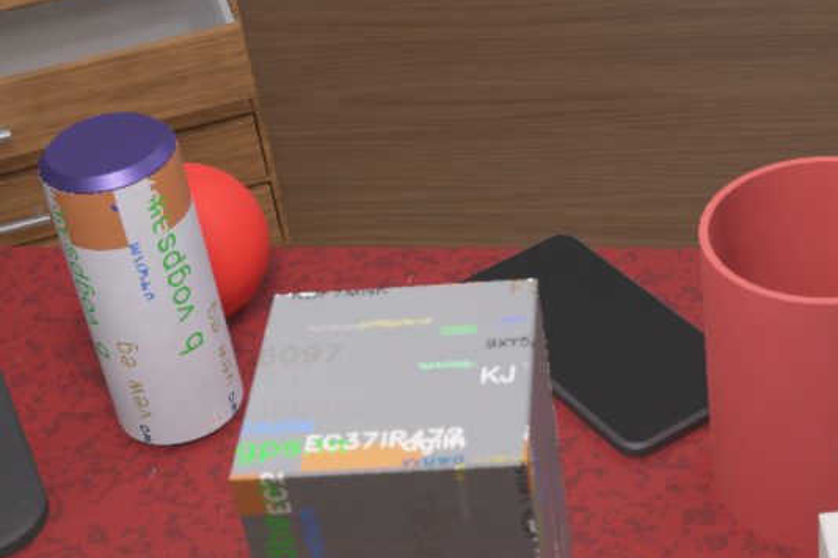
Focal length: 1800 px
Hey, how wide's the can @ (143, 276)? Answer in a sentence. The can @ (143, 276) measures 5.1 cm across.
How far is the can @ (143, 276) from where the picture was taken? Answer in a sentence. Along the camera's viewing axis, the can @ (143, 276) is 68.5 cm out.
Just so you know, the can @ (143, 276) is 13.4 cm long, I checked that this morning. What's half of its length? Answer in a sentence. That comes to 6.7 cm.
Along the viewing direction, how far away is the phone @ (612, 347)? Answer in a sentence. Relative to the camera, the phone @ (612, 347) sits at a depth of 72 cm.
